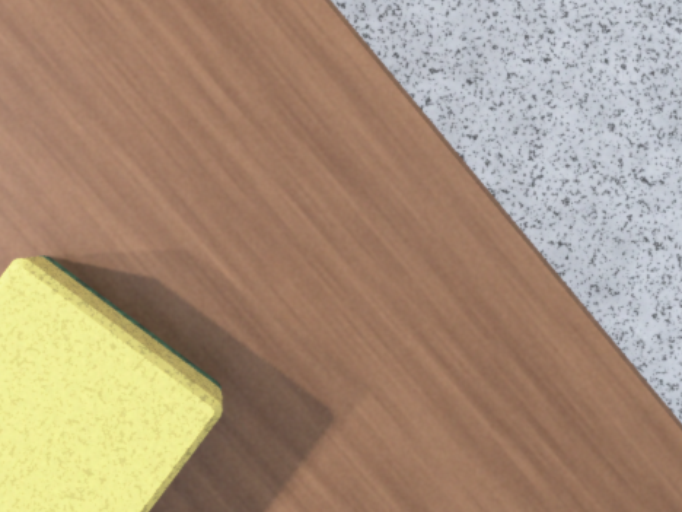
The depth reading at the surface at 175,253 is 21 centimetres.
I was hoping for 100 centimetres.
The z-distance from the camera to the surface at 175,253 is 21 centimetres.
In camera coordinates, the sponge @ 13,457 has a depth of 18 centimetres.
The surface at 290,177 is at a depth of 22 centimetres.
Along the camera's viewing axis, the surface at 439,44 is 100 centimetres out.
